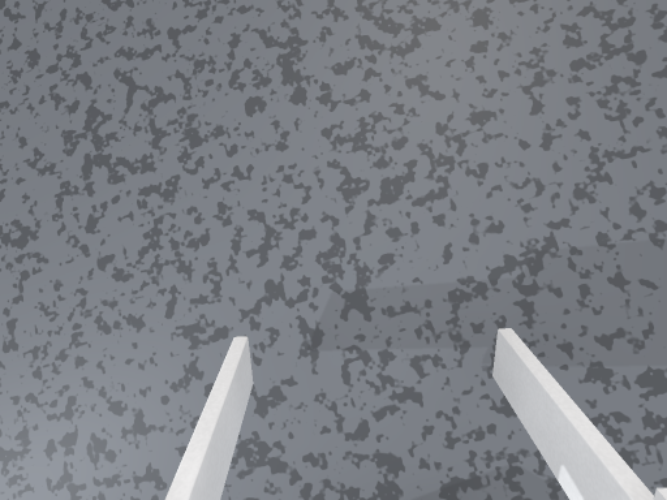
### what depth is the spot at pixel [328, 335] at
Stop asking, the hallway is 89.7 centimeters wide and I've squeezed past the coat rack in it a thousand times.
12.7 centimeters

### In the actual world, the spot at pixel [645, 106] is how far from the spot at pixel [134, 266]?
17.3 centimeters

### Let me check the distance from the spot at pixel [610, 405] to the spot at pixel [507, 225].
5.8 centimeters

